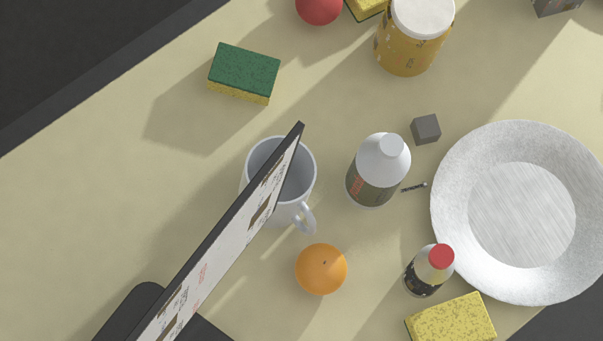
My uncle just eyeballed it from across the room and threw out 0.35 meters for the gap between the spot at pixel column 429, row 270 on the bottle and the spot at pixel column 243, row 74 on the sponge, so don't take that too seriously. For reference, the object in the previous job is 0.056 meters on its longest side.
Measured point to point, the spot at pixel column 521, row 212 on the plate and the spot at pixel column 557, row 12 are 0.3 meters apart.
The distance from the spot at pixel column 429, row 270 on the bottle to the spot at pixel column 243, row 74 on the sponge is 0.36 meters.
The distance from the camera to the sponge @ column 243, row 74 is 1.72 meters.
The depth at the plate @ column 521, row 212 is 1.74 meters.
